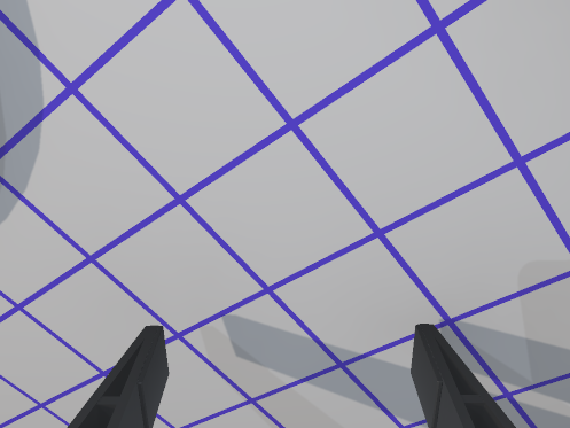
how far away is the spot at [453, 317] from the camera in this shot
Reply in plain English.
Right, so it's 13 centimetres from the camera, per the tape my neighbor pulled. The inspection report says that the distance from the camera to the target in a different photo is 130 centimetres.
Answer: It's 13 centimetres, as stated.
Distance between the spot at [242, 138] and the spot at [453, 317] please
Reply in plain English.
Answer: Straight line: 7.2 centimetres.
